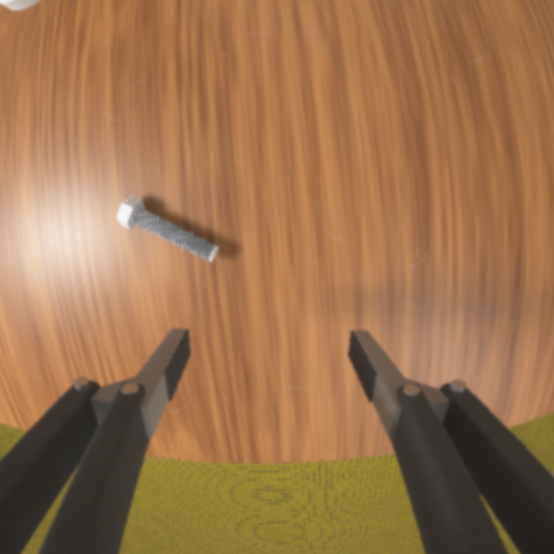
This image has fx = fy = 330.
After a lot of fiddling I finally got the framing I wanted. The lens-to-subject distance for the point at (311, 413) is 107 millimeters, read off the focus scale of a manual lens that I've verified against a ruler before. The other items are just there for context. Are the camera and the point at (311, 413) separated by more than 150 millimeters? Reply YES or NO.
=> NO
